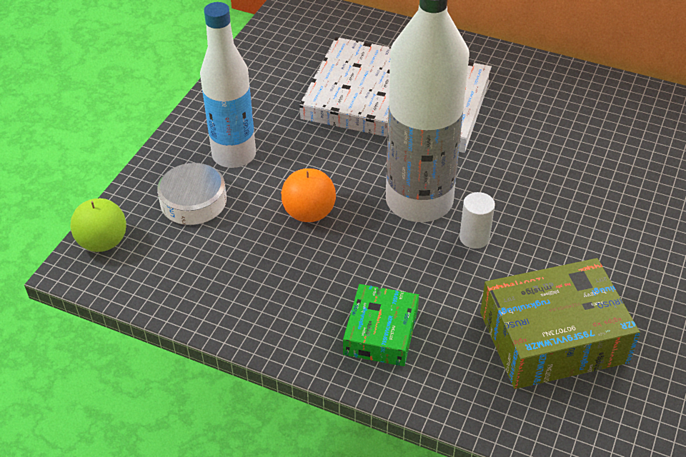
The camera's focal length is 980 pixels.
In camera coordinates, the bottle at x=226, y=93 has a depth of 122.2 centimetres.
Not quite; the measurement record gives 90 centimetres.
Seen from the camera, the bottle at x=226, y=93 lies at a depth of 90 centimetres.
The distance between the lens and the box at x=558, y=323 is 78.3 centimetres.
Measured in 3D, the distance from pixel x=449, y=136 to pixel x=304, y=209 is 14.8 centimetres.
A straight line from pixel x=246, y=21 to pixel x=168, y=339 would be 116.9 centimetres long.
